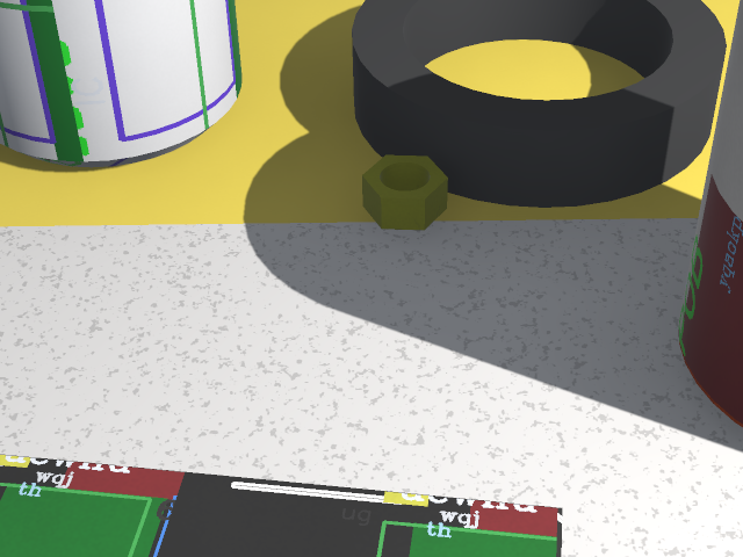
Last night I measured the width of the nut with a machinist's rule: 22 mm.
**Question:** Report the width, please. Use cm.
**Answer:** 2.2 cm

